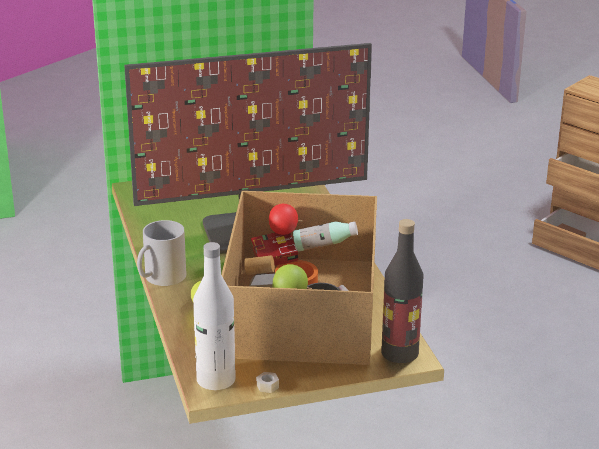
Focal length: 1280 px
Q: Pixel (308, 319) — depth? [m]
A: 2.52
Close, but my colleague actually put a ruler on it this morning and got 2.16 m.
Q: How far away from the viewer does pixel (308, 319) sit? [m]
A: 2.16
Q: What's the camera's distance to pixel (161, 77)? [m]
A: 2.38
